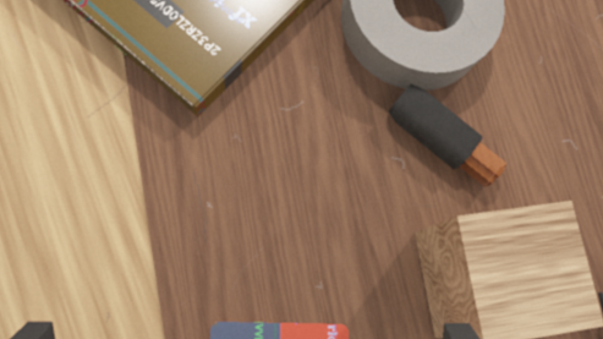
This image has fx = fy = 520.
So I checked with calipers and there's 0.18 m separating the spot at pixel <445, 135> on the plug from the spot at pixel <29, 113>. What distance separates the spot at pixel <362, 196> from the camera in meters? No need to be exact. 0.23
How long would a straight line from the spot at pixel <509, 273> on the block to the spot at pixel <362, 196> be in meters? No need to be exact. 0.07
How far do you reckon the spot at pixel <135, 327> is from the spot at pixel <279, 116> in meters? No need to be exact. 0.11
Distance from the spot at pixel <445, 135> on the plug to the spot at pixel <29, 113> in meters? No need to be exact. 0.18
